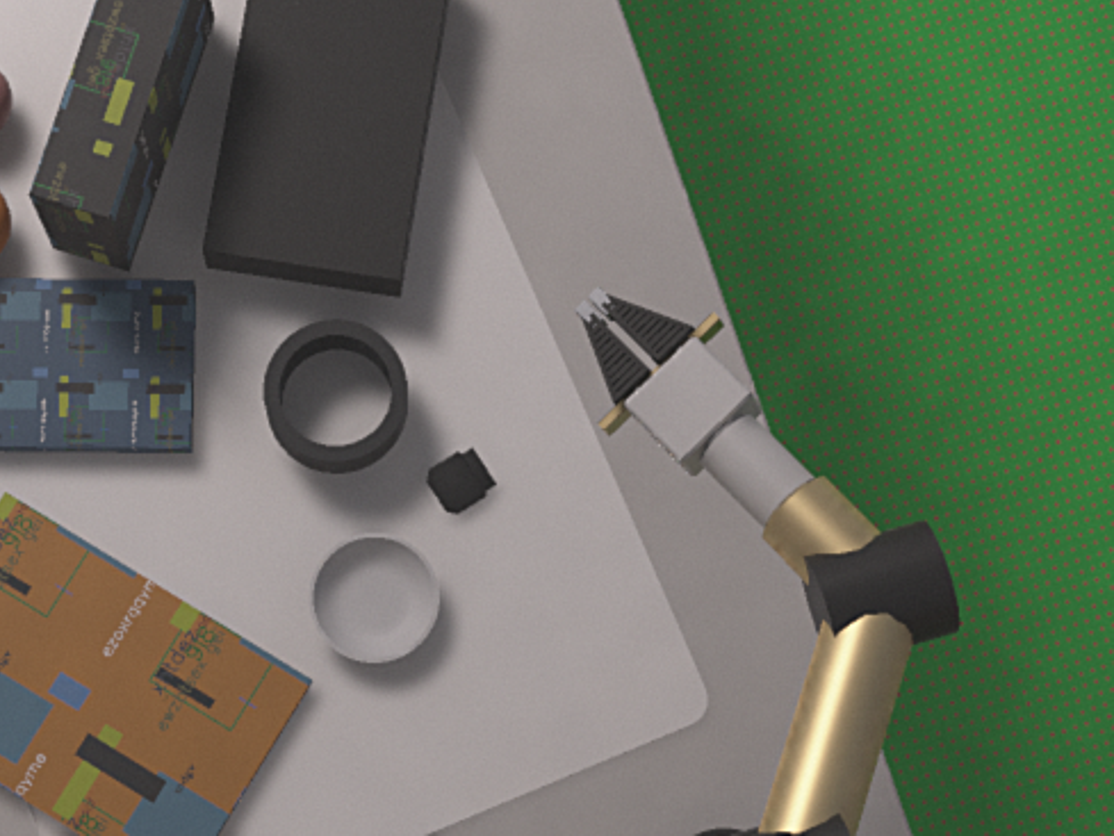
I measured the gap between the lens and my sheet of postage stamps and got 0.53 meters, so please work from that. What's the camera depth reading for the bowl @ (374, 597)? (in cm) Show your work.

Physical span ≈ 8.6 cm
Endpoints: (310, 597), (438, 597)
Span in pixels = 438 - 310 = 128 px
Focal length ≈ 3350 px
Depth = focal length · physical span / span in pixels = 3350 · 8.6 / 128 = 225.1 cm
